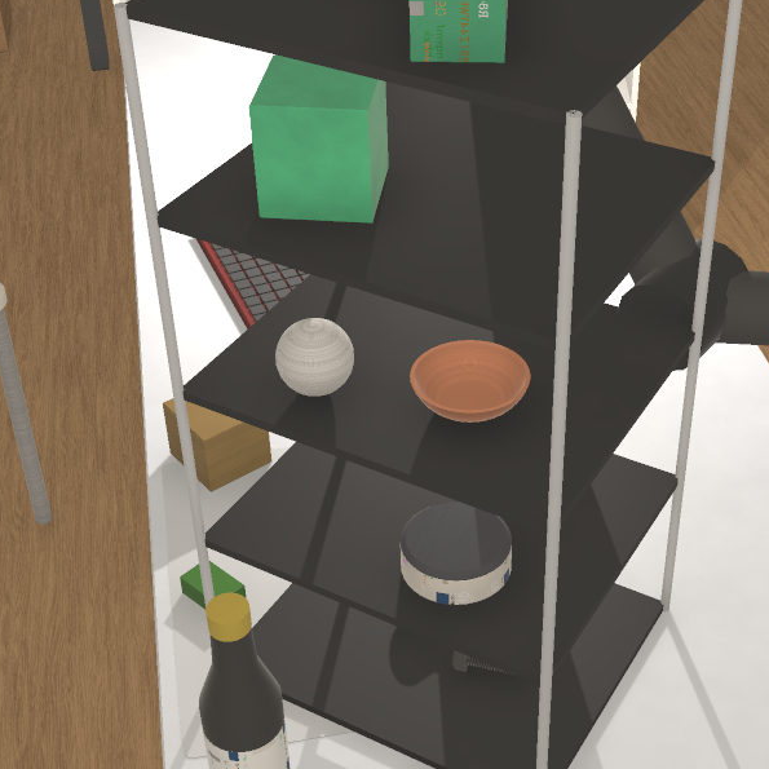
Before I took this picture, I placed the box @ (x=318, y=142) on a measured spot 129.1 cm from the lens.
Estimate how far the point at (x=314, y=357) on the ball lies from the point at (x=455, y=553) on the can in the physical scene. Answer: 26 cm
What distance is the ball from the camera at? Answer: 141.4 cm
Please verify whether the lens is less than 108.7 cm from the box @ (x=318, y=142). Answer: No
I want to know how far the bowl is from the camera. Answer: 147.3 cm
